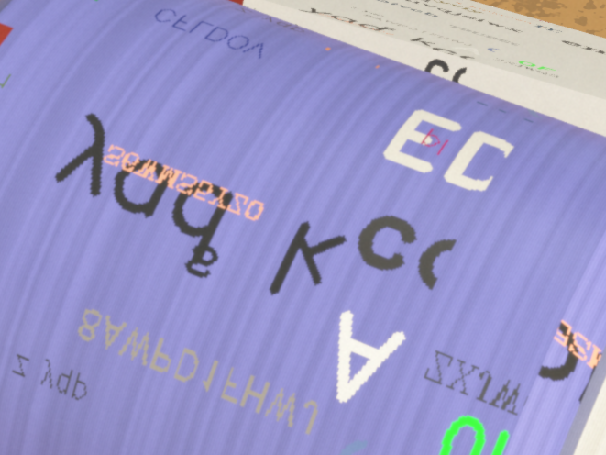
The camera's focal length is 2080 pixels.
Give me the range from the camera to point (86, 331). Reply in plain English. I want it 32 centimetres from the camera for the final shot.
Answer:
25.5 centimetres, roughly.
